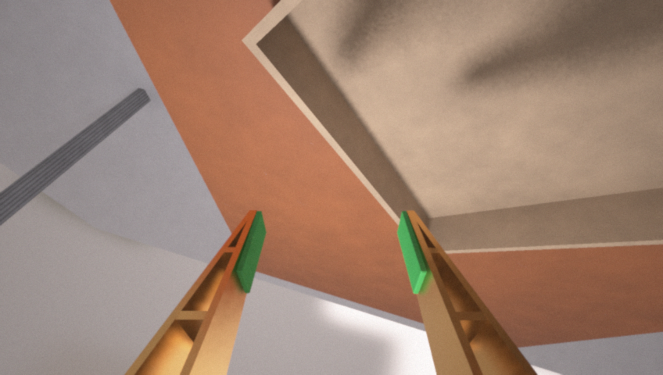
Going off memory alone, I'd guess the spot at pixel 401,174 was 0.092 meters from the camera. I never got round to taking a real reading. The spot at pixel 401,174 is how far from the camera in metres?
0.302

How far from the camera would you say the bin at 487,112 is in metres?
0.216

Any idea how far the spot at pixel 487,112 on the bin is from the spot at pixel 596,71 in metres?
0.066

